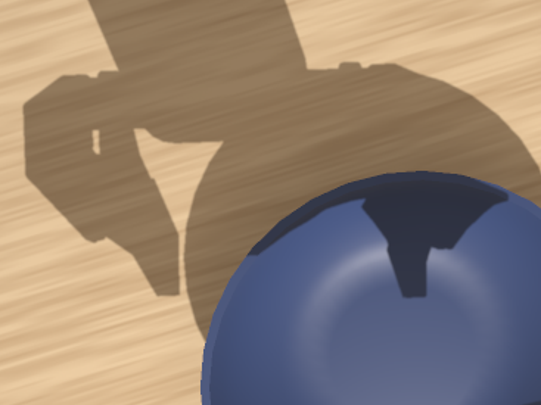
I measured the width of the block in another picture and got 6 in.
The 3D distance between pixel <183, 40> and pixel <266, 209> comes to 3 in.
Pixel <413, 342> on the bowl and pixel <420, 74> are 4 in apart.
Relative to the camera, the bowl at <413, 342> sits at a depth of 8 in.
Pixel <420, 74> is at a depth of 8 in.
